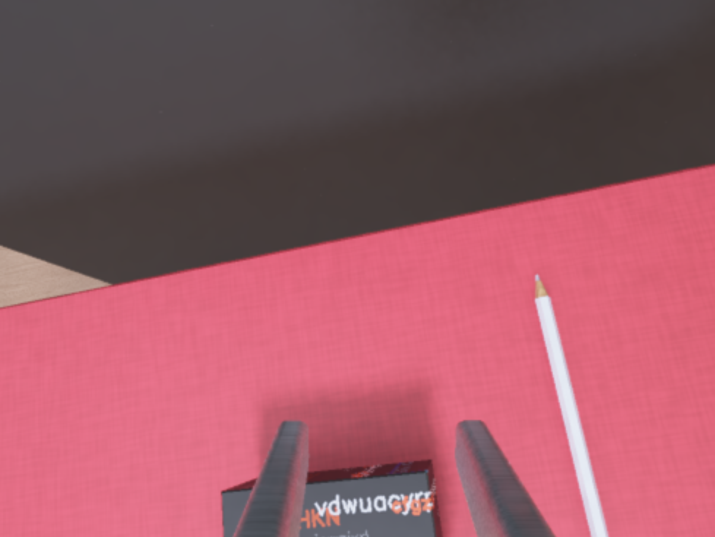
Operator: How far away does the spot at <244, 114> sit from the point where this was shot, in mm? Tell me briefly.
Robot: I'd say 595 millimetres.
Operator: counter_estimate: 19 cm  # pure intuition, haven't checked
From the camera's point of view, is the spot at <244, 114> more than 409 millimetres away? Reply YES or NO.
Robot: YES
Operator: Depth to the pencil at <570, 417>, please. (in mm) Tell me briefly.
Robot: 274 millimetres or so.
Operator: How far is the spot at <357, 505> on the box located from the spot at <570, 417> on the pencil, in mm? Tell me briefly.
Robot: It's about 113 millimetres.
